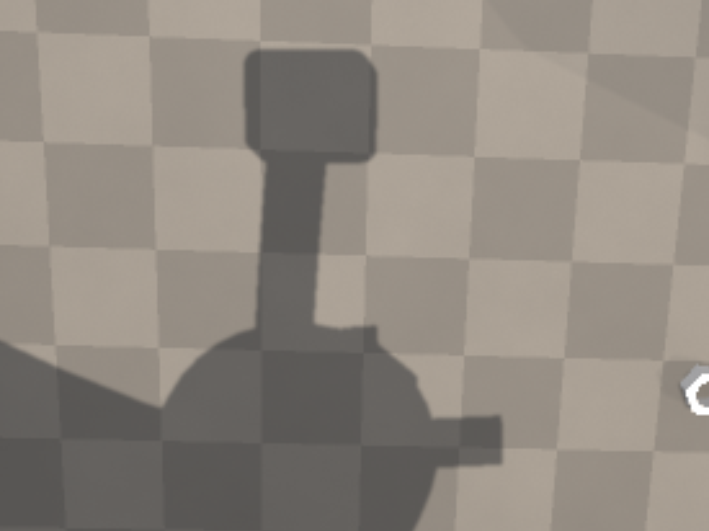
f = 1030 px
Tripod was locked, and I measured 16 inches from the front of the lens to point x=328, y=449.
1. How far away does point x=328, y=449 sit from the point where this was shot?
That's 16 inches.
